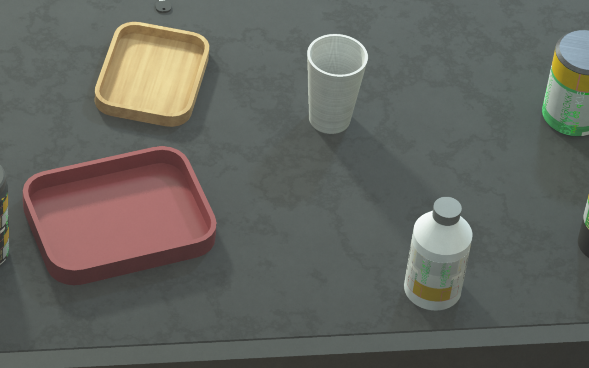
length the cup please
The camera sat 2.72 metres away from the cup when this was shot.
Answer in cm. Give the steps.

Distance = 272.0 cm (your figure)
Edges: (337, 34), (337, 133)
Apparent size = 133 - 34 = 99 px
Focal length ≈ 2350 px
Actual size = distance * apparent size / focal length = 272.0 * 99 / 2350 = 11.5 cm
